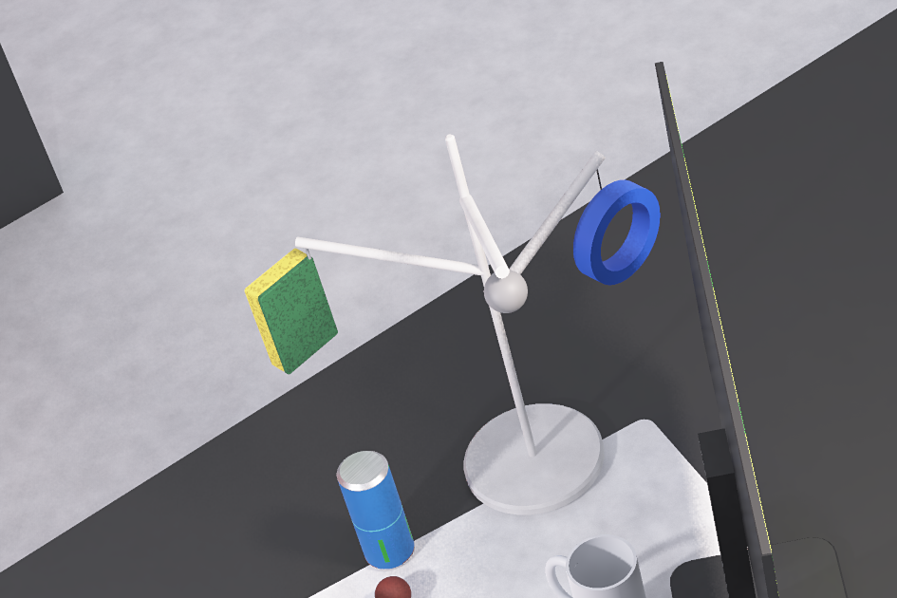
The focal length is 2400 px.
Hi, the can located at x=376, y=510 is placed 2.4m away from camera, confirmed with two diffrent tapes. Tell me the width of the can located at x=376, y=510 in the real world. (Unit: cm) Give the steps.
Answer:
Distance = 240.0 cm (as stated)
Edge pixels: (351, 518), (400, 502)
Span in the image = sqrt((400 - 351)**2 + (518 - 502)**2) = 52 px
True span = distance * span in the image / focal length = 240.0 * 52 / 2400 = 5.2 cm
